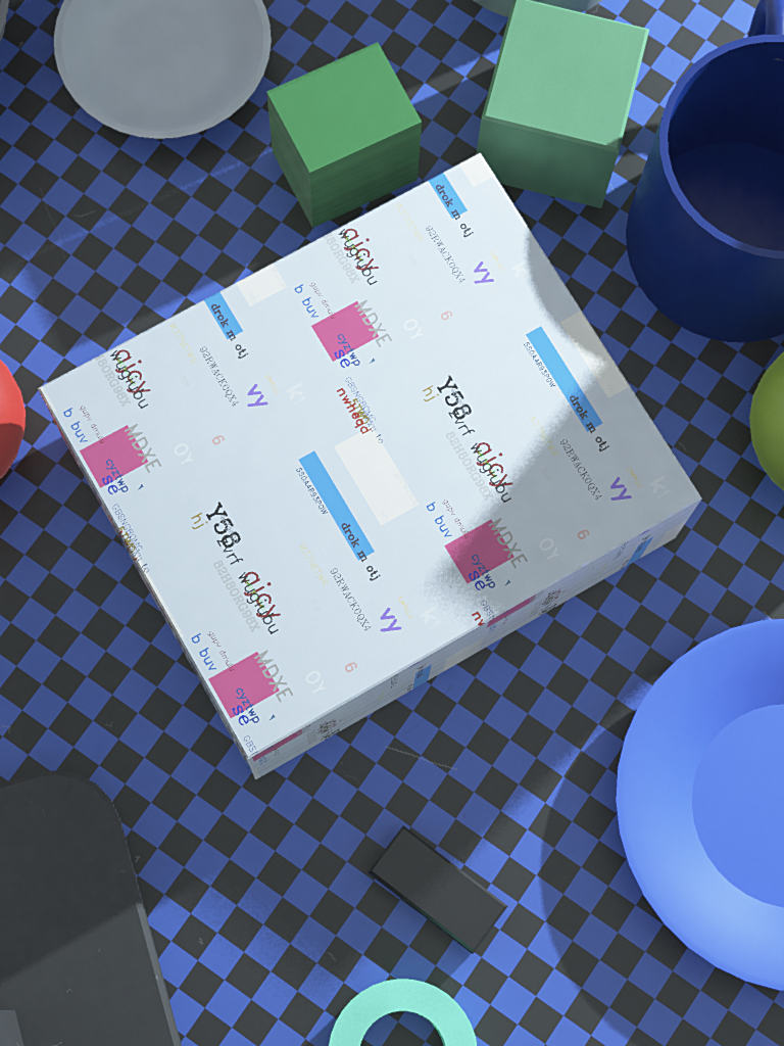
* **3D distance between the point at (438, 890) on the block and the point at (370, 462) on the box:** 162 millimetres.
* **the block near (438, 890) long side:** 49 millimetres.
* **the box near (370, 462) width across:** 192 millimetres.
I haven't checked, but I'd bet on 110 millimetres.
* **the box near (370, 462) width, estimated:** 192 millimetres.
